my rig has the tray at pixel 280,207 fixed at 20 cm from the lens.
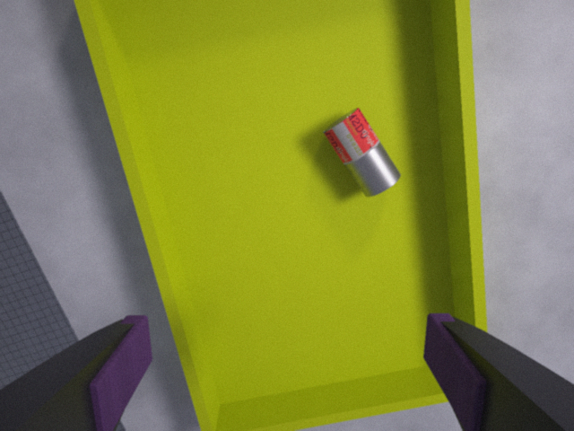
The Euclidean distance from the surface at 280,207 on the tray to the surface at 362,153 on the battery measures 5.4 cm.
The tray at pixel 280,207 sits 20 cm from the camera.
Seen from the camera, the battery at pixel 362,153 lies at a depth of 17.4 cm.
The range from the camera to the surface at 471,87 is 16.5 cm.
